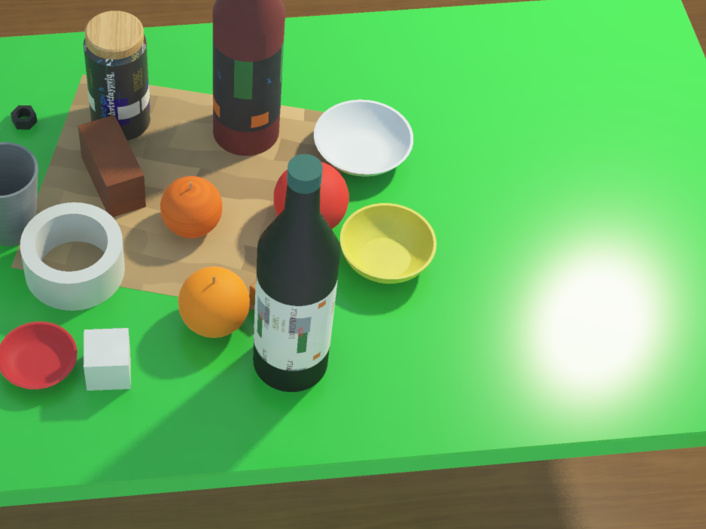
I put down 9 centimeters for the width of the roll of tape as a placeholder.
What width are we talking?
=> It measures about 10 centimeters.
